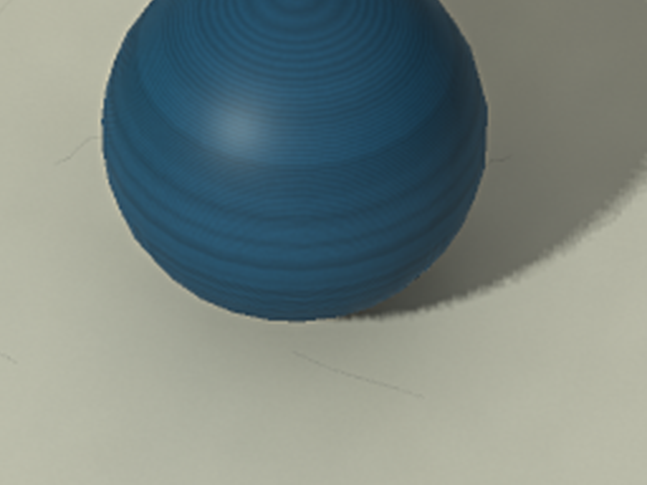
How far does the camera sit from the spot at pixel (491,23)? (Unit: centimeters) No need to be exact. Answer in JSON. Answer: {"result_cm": 62}
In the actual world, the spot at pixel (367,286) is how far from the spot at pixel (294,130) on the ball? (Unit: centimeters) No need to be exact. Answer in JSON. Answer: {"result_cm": 3}
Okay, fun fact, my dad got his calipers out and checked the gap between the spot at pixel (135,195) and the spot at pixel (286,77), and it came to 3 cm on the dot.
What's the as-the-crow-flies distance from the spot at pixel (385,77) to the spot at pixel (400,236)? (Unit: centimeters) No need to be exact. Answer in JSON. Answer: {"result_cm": 2}
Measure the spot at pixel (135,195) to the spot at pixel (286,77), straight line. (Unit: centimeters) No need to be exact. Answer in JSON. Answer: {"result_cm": 3}
